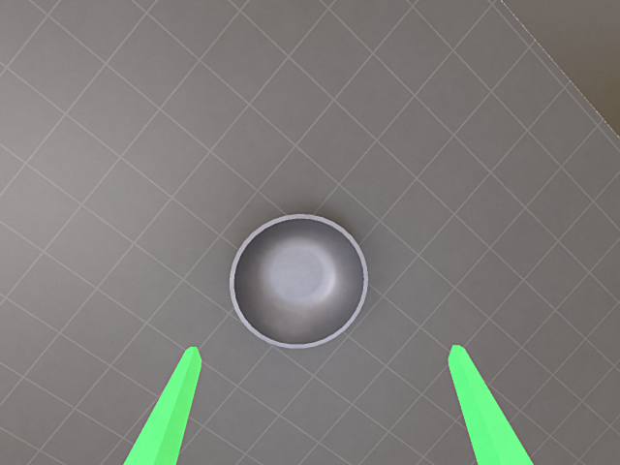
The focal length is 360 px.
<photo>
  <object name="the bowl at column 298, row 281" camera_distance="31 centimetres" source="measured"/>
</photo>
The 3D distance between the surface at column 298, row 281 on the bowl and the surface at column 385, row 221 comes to 9.3 centimetres.
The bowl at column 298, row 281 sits 31 centimetres from the camera.
